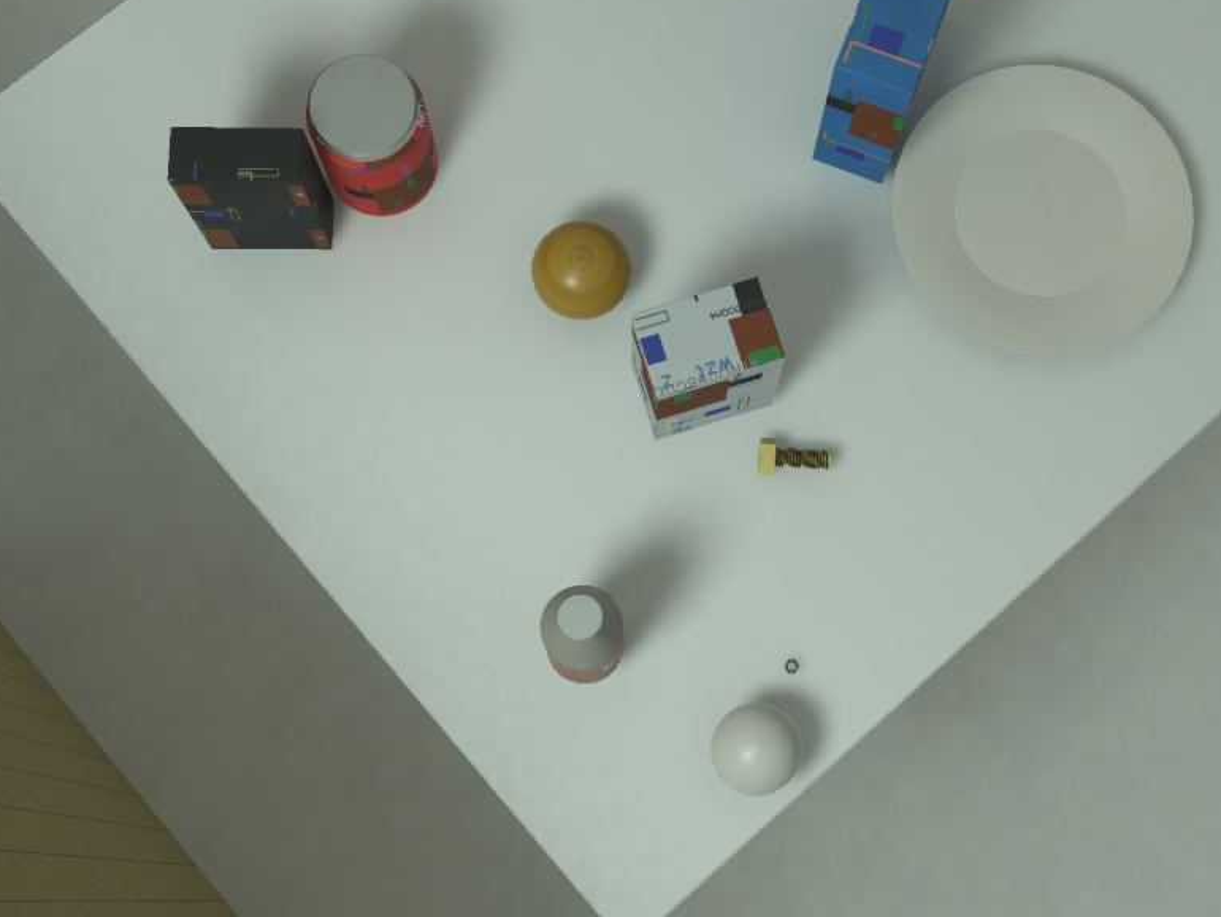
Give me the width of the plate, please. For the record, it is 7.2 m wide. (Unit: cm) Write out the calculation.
7.2 m can't be right, so I'll go by the picture.
Depth ≈ 179.3 cm
Endpoints: (893, 210), (1191, 210)
Size in pixels = 1191 - 893 = 298 px
Focal length ≈ 2270 px
Real size = depth · size in pixels / focal length = 179.3 · 298 / 2270 = 23.5 cm
